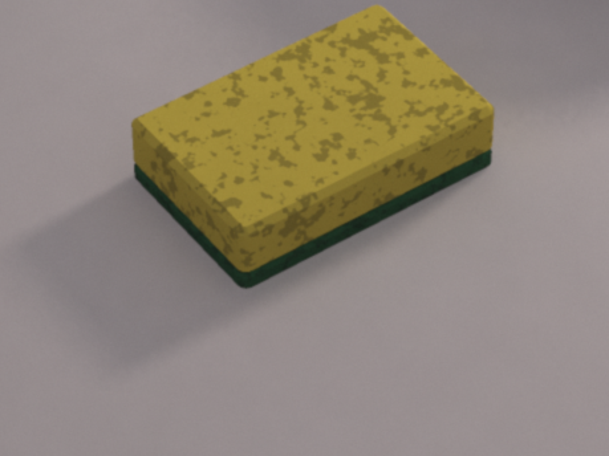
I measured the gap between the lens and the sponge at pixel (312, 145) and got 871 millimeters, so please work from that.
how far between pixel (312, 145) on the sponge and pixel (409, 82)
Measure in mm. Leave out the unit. 39
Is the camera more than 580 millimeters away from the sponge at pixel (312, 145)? Yes.
